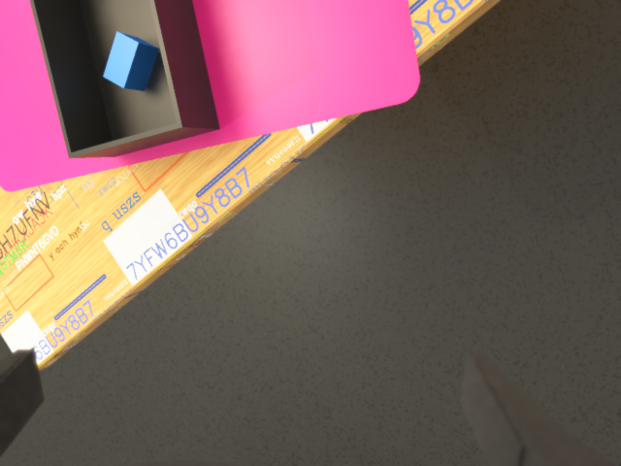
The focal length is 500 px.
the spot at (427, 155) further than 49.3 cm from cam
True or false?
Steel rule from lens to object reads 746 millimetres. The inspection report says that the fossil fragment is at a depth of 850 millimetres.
True
